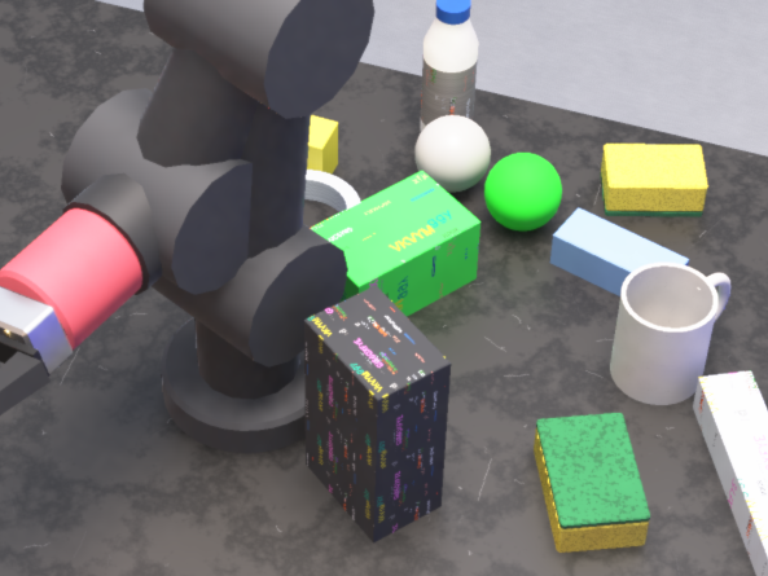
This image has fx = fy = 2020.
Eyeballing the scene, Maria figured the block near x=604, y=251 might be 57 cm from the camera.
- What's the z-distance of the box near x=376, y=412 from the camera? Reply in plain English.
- The box near x=376, y=412 sits about 141 cm away.
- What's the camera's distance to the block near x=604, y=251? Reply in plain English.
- The block near x=604, y=251 sits about 169 cm away.
